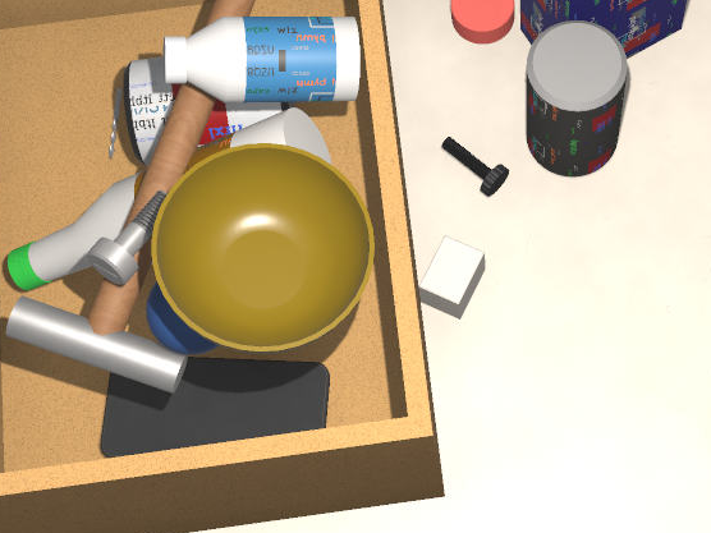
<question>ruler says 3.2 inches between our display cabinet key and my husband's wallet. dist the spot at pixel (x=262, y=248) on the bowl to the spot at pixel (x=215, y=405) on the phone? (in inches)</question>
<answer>5.5 inches</answer>
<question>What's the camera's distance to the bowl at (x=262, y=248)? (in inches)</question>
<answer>42.9 inches</answer>
